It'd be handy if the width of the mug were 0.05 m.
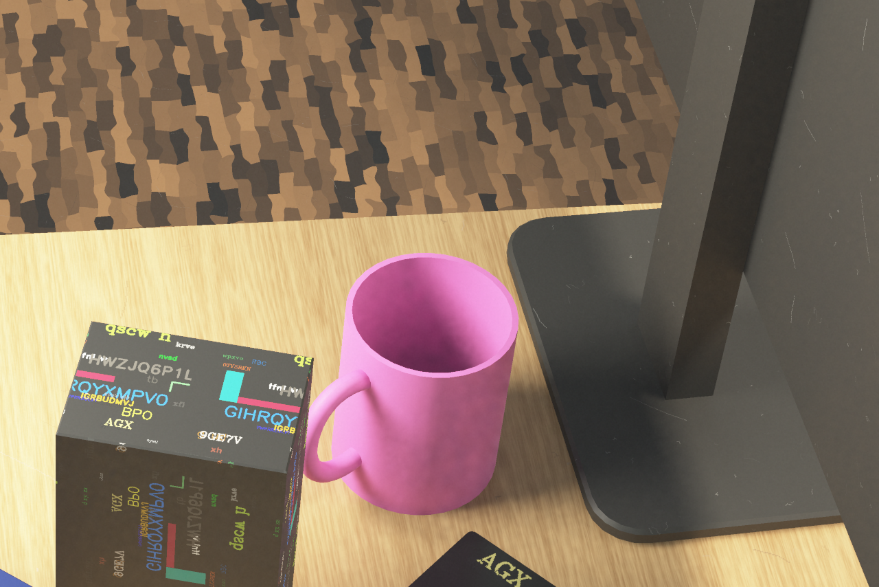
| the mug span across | 0.08 m |
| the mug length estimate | 0.13 m |
